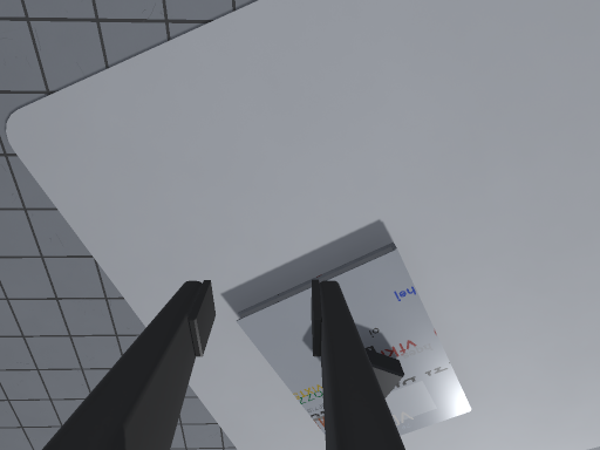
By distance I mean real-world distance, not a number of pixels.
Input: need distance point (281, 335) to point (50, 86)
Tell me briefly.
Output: It's about 20 cm.
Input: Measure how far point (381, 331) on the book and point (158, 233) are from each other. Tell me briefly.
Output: ~16 cm
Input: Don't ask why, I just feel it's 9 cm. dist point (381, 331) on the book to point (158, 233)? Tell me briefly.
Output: I'd say 16 cm.
